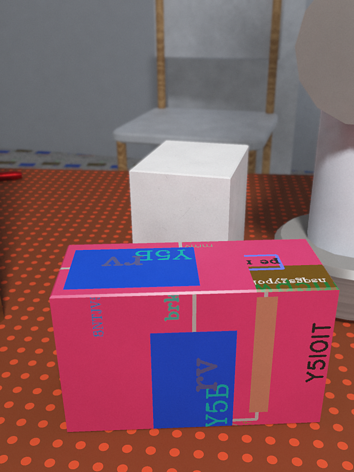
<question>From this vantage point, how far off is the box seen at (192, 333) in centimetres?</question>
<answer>20.2</answer>
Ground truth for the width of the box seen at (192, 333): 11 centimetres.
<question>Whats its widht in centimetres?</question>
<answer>11</answer>
